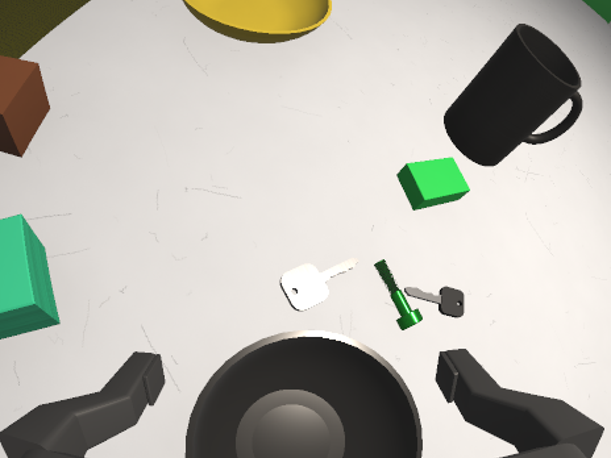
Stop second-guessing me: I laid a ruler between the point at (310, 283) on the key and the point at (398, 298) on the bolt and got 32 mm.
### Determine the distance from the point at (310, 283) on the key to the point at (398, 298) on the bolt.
32 mm

